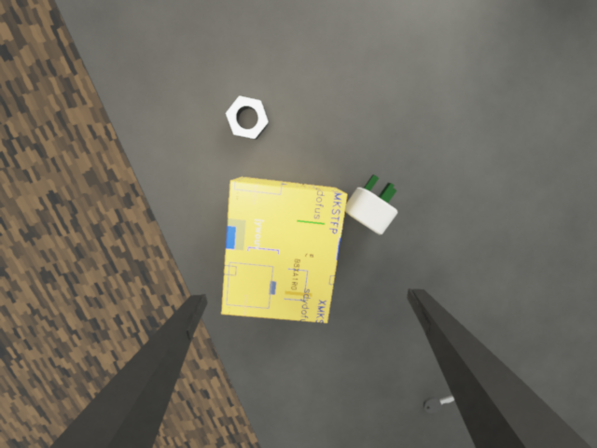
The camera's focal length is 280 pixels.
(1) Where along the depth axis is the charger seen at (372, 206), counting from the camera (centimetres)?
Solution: 24.6
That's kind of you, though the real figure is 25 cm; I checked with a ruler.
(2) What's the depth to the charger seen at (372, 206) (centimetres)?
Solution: 25
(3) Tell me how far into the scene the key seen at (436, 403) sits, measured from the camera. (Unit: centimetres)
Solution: 34.3
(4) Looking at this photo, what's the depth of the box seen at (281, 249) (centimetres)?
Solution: 23.5
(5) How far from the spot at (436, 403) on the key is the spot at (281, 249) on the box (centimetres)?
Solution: 29.3
